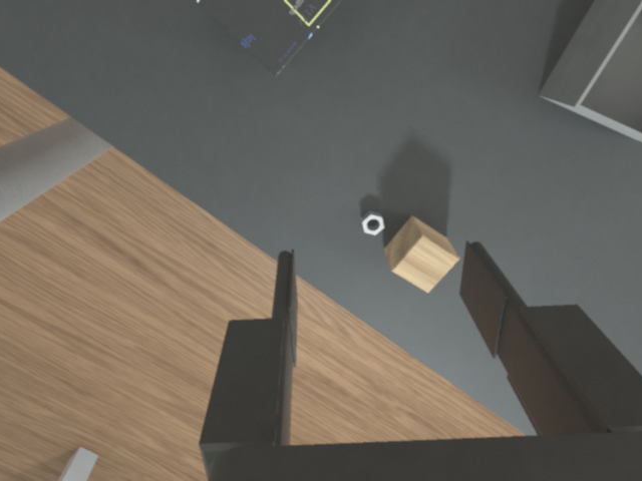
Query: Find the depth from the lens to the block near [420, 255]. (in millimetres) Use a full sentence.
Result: The camera sees the block near [420, 255] at a depth of 340 millimeters.
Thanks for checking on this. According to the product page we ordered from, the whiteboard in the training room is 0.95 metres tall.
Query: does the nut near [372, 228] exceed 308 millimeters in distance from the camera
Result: yep
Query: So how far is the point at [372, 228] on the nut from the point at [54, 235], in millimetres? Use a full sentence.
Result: The direct distance between the point at [372, 228] on the nut and the point at [54, 235] works out to 1139 millimeters.
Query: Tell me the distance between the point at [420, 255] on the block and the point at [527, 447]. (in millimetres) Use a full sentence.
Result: The direct distance between the point at [420, 255] on the block and the point at [527, 447] works out to 268 millimeters.
